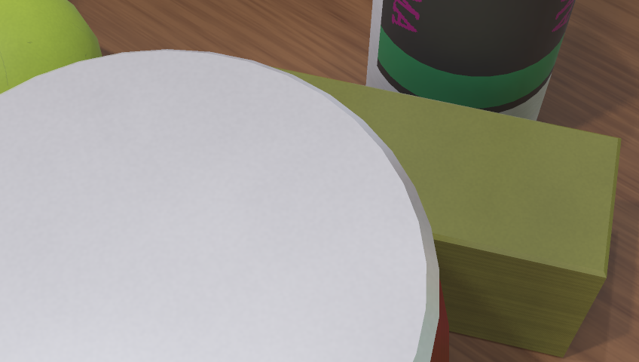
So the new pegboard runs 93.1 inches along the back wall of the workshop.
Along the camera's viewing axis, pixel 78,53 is 10.3 inches out.
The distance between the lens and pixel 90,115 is 5.8 inches.
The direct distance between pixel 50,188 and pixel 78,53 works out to 5 inches.
